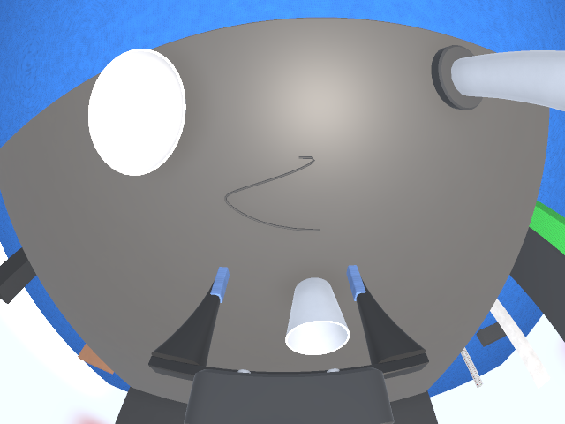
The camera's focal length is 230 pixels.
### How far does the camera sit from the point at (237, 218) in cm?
31 cm.

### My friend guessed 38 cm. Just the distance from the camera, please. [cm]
31 cm.

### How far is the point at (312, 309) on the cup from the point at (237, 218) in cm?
15.7 cm.

